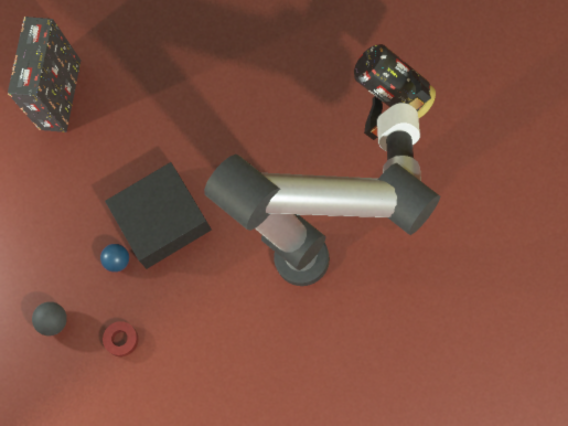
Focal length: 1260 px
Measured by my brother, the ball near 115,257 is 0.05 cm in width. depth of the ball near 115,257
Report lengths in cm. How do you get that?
0.05 cm can't be right, so I'll go by the picture.
Physical size ≈ 5.4 cm
Endpoints: (100, 258), (128, 258)
Size in pixels = 128 − 100 = 28 px
Distance = focal length × physical size ÷ size in pixels = 1260 × 5.4 ÷ 28 = 243.0 cm
